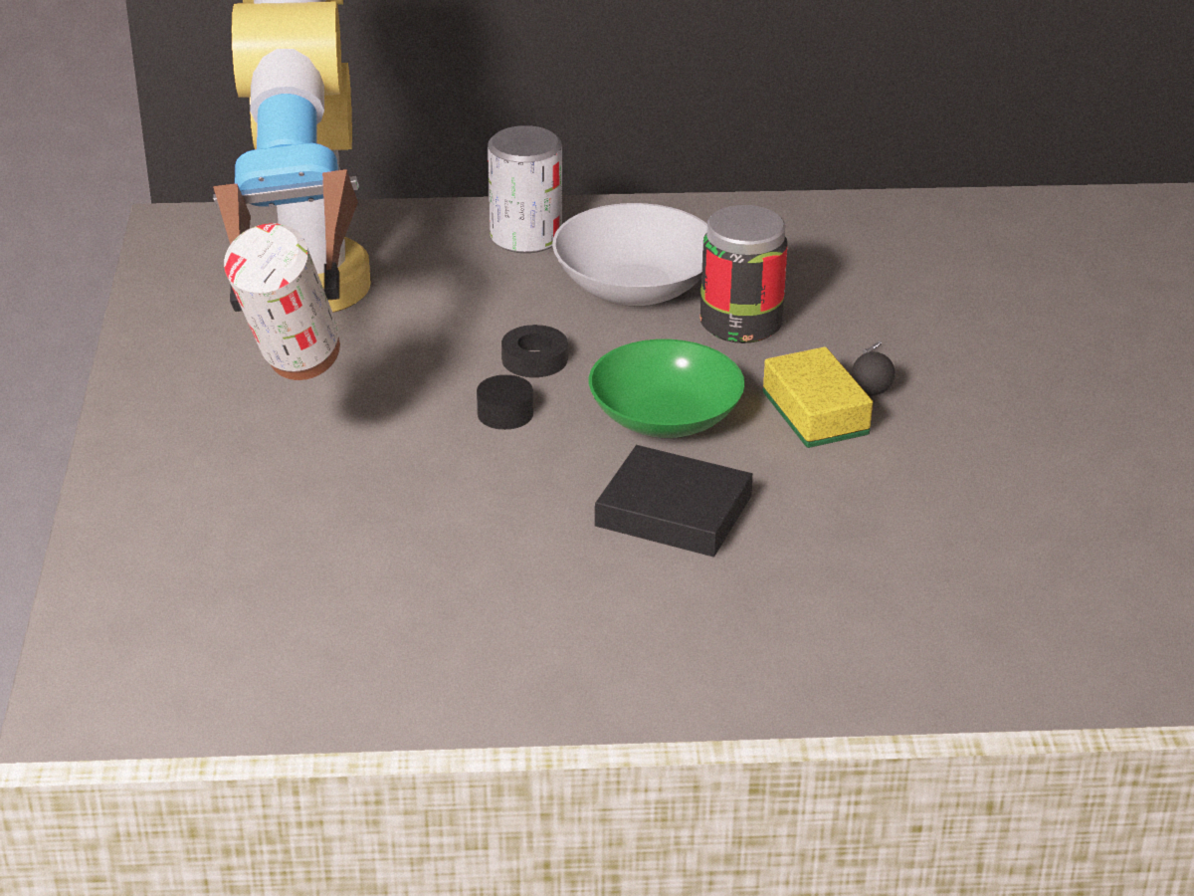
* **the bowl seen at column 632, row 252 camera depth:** 2.19 m
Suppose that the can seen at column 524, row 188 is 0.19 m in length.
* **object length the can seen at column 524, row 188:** 0.19 m
